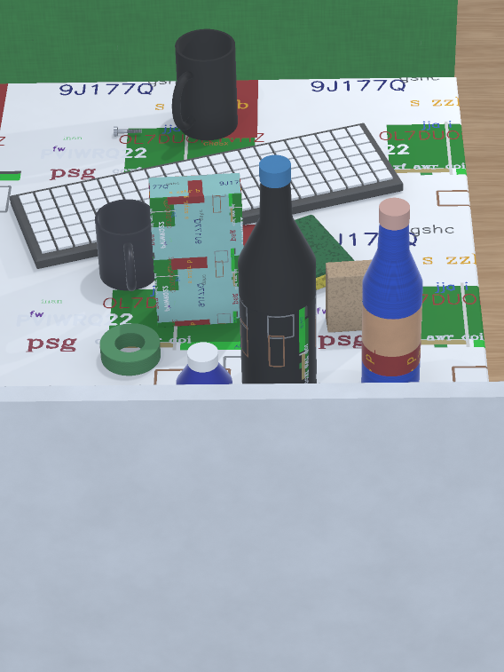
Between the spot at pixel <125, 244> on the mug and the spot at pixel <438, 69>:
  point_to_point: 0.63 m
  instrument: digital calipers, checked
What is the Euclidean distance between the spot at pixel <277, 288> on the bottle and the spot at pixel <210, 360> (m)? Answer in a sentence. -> In the real scene, the spot at pixel <277, 288> on the bottle and the spot at pixel <210, 360> are separated by 0.09 m, point to point.
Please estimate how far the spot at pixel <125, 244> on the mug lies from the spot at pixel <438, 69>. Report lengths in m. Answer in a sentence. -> Between the spot at pixel <125, 244> on the mug and the spot at pixel <438, 69>, the distance is 0.63 m.
